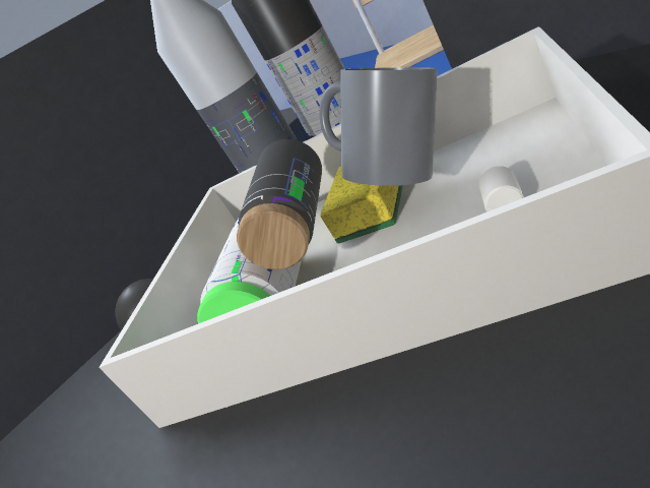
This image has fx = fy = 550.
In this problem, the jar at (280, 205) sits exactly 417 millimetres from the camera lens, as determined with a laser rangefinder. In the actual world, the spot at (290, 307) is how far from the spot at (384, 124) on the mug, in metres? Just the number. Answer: 0.178
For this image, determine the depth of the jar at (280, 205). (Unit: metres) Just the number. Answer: 0.417
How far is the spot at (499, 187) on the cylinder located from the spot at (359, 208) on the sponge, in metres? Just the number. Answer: 0.139
